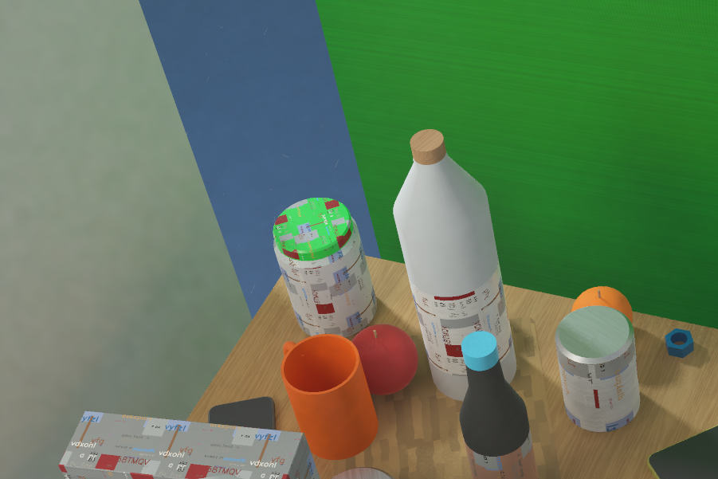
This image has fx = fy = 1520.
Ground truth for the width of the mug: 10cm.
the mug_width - 10cm
